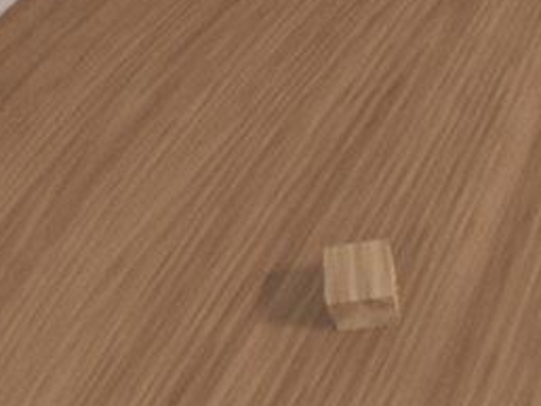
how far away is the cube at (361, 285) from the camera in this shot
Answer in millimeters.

247

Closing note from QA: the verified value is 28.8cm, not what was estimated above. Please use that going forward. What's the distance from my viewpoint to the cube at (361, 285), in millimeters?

288

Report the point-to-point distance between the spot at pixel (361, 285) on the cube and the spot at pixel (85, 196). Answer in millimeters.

275

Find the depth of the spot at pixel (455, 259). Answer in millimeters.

318

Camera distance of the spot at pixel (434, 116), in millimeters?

393

